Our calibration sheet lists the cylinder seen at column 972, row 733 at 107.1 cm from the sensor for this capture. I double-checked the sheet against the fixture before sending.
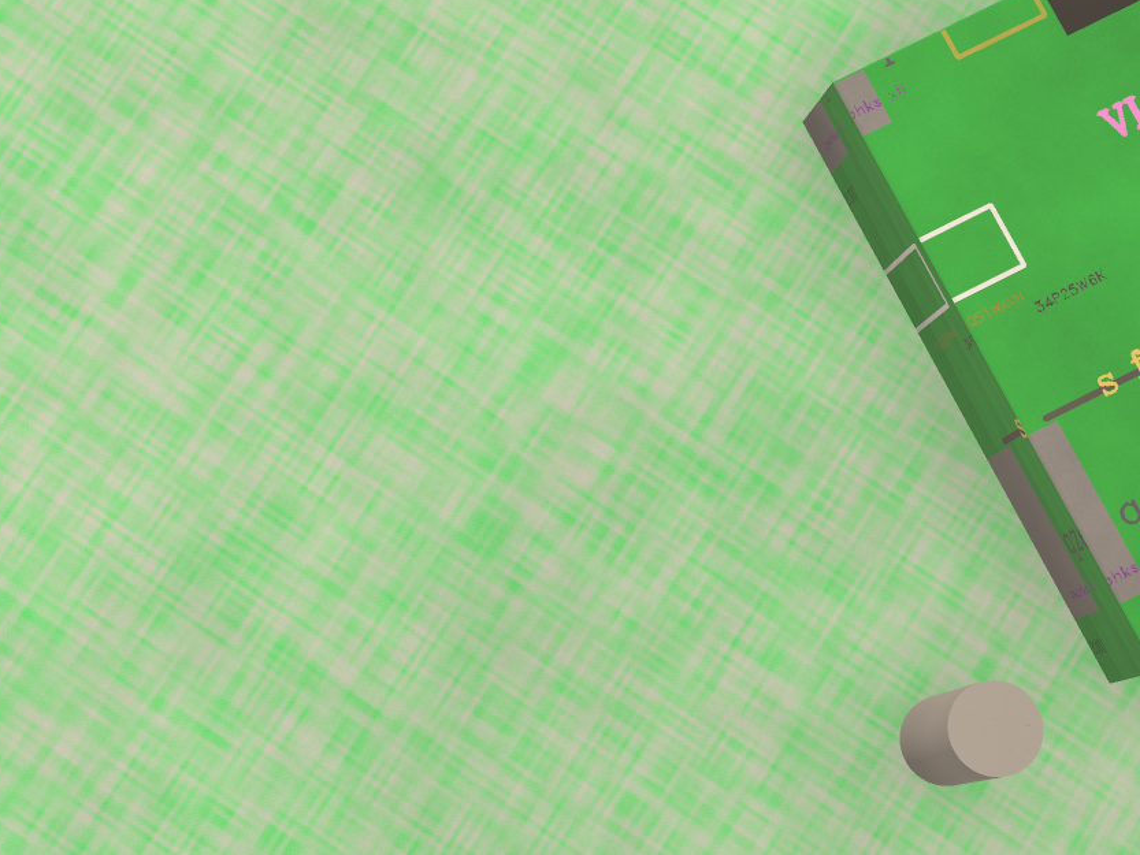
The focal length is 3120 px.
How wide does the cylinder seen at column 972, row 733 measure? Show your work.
Depth ≈ 107.1 cm (given)
Edge pixels: (960, 688), (983, 780)
Size in the image = √((983 - 960)² + (780 - 688)²) = 95 px
Real size = depth × size in the image / focal length = 107.1 × 95 / 3120 = 3.3 cm
